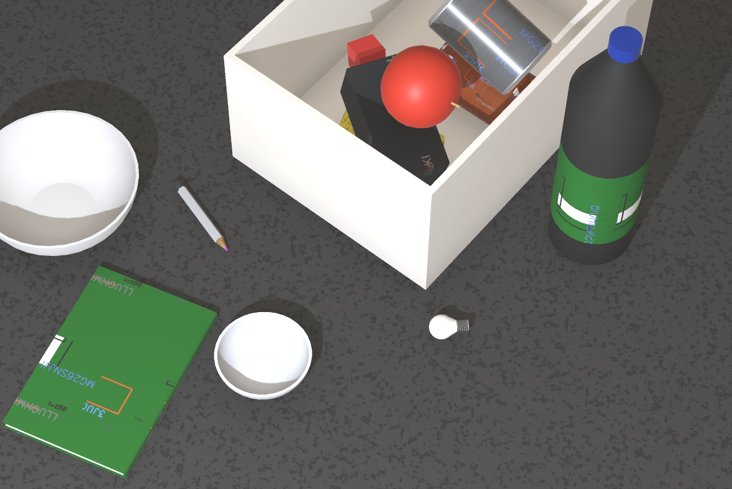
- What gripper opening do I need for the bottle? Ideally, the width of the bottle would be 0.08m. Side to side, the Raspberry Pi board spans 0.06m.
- 0.09m.
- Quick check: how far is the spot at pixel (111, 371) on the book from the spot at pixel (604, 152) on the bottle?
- 0.52m.
